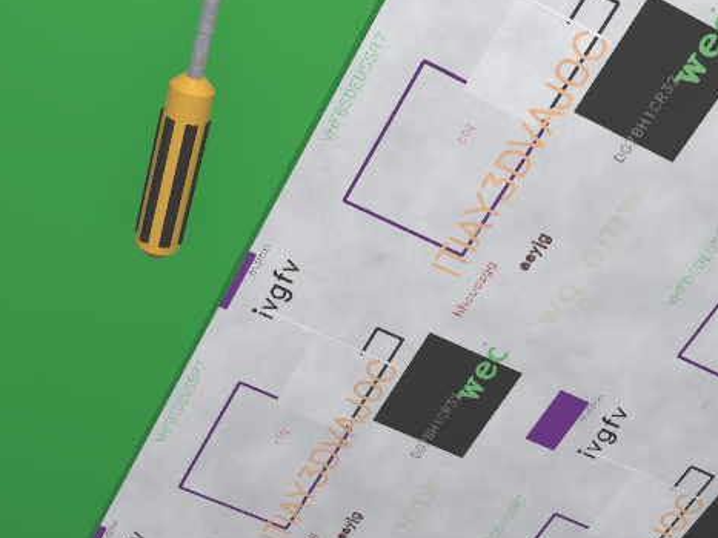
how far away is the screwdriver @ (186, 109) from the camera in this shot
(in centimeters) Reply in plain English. Roughly 24.7 cm from the viewpoint.
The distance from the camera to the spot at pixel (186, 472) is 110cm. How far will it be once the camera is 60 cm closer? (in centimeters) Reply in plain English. Going by the figure you gave, it's 50 cm.
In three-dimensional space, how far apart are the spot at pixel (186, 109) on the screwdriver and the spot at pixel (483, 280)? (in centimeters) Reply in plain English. It comes to 78.1 cm.
